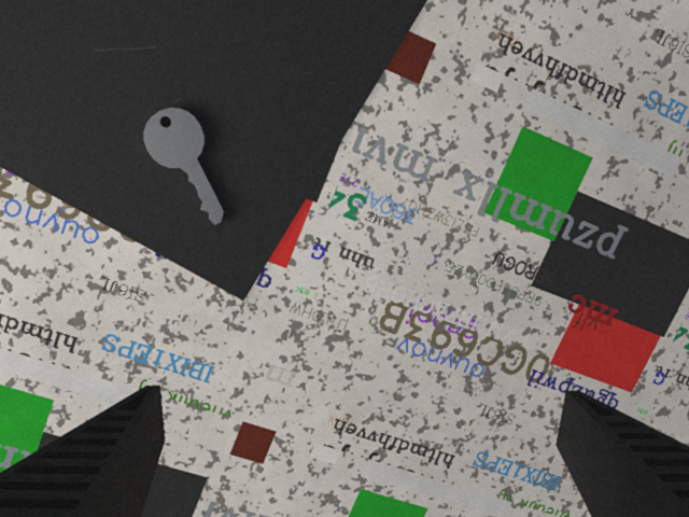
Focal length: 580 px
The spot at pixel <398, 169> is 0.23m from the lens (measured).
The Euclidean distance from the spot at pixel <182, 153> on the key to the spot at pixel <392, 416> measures 0.14m.
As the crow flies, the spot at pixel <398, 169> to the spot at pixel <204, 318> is 0.1m.
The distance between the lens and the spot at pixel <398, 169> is 0.23m.
